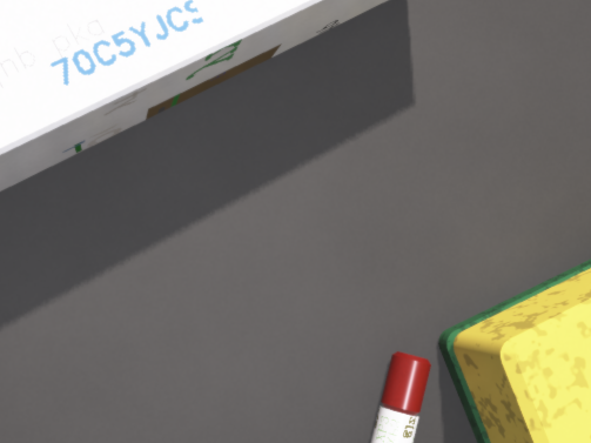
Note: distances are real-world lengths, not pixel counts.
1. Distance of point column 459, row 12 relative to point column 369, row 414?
9.5cm.
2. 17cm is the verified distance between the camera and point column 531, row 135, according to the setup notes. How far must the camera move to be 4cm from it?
13cm.
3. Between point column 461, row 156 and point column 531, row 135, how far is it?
2cm.
